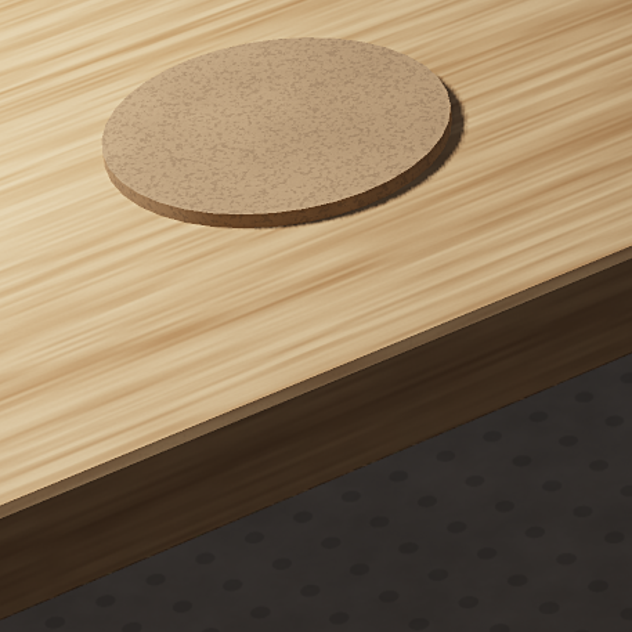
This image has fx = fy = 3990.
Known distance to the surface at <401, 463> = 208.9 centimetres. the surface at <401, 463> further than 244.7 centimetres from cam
no
